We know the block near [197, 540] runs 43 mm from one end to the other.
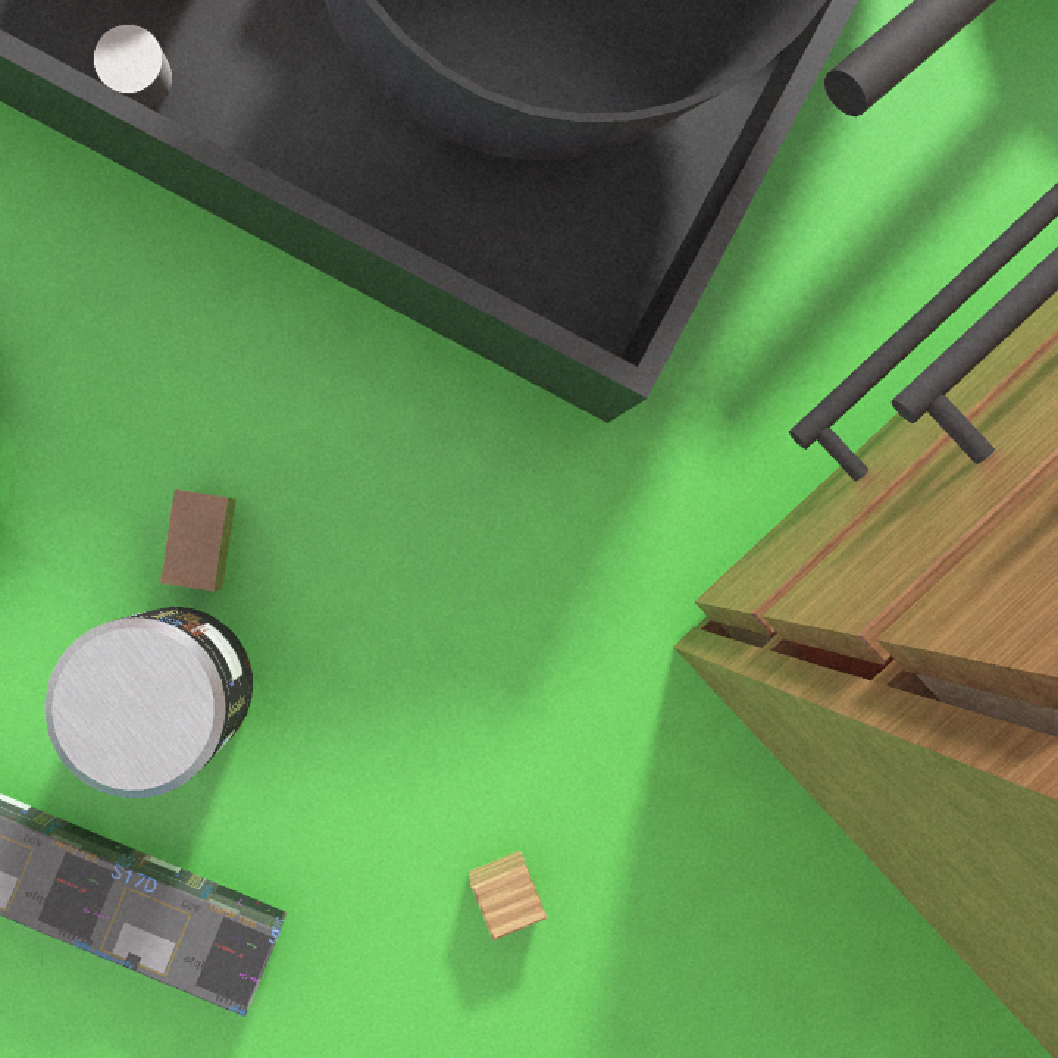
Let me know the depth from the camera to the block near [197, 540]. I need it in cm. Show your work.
Real span ≈ 4.3 cm (given)
Edges: (191, 586), (205, 494)
Span in pixels = sqrt((205 - 191)^2 + (586 - 494)^2) = 93 px
Focal length ≈ 1450 px
Distance from the camera = focal length * real span / span in pixels = 1450 * 4.3 / 93 = 67.0 cm
